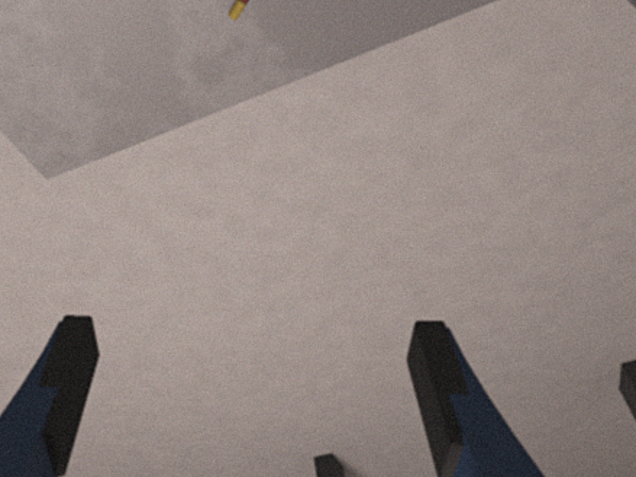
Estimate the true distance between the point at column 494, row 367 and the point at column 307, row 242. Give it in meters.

1

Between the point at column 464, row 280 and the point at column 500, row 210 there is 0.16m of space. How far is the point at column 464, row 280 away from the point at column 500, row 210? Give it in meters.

0.16

